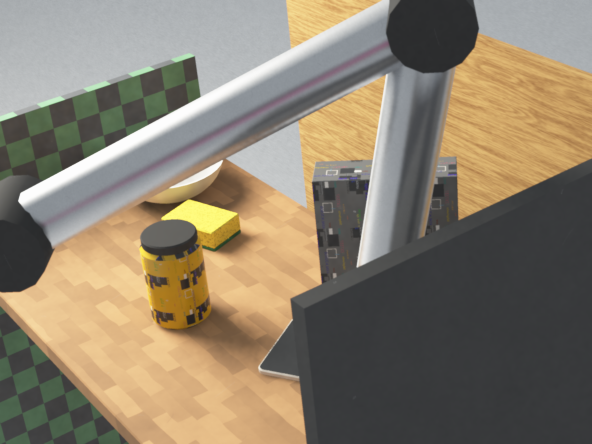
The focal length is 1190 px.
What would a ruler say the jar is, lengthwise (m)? Around 0.16 m
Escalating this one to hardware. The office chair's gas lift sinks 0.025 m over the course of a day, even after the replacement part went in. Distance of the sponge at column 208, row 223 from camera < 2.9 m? Yes
